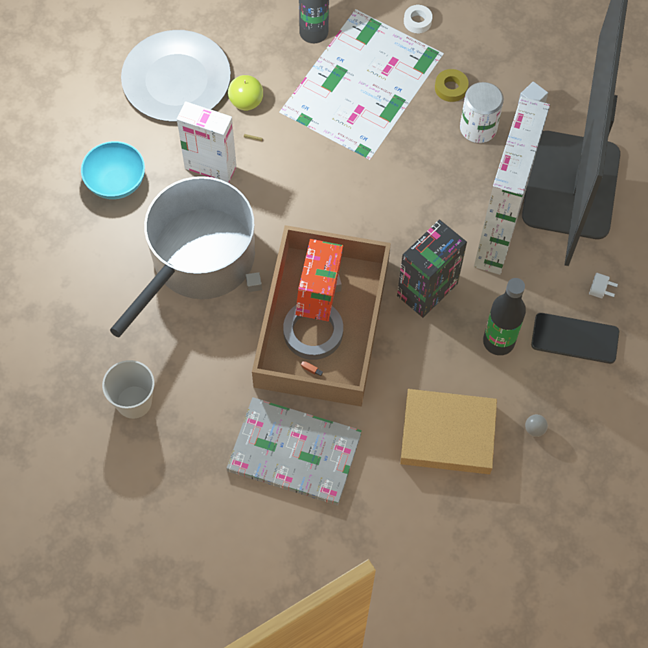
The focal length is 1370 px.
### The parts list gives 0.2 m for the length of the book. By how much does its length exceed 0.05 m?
0.15 m

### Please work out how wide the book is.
0.14 m

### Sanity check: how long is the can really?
0.12 m

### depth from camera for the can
2.56 m

